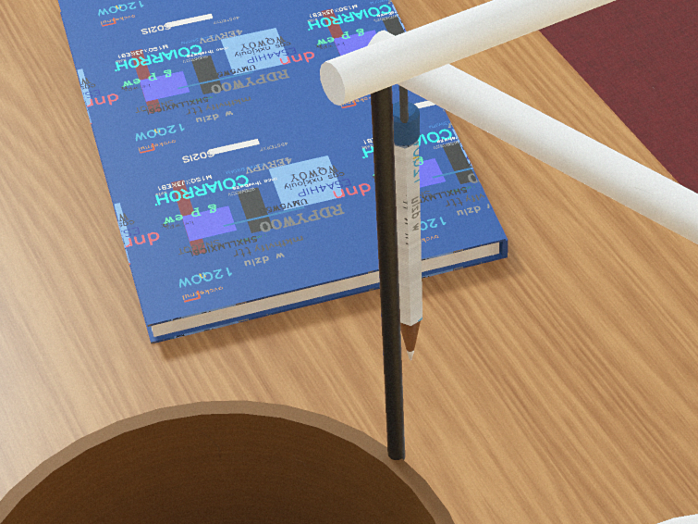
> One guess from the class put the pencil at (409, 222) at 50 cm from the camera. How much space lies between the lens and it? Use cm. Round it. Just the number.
46
